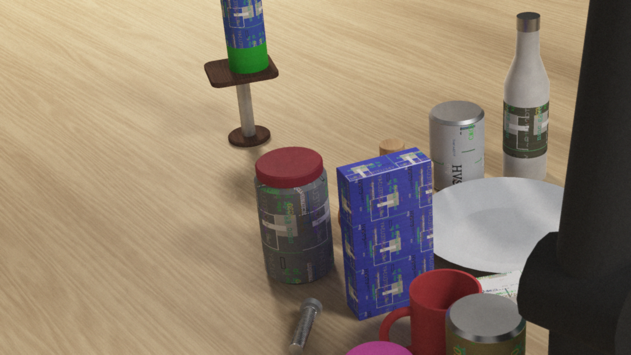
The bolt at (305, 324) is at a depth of 104 cm.
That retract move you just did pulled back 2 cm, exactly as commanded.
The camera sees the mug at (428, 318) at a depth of 94 cm.
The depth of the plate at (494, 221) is 122 cm.
